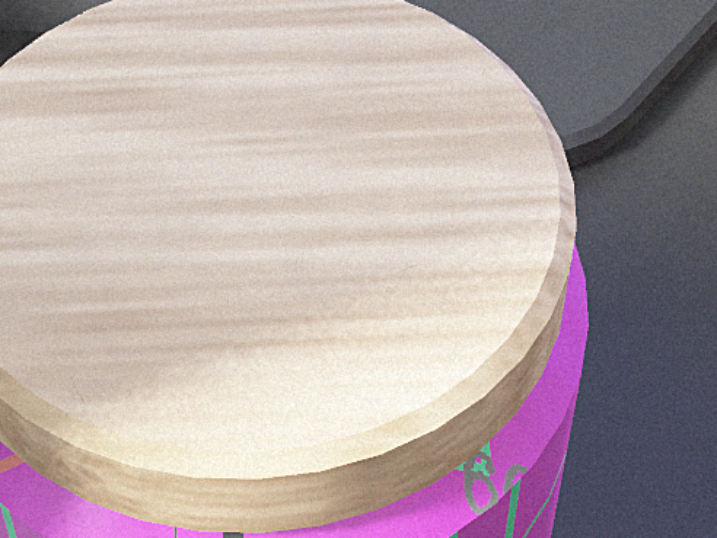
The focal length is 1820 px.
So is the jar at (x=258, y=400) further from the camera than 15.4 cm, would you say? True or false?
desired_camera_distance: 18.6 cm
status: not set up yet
true
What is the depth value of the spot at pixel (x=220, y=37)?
approximately 22.2 cm
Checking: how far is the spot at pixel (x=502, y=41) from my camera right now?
approximately 39.1 cm
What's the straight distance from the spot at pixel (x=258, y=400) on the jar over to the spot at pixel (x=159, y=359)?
approximately 1.2 cm
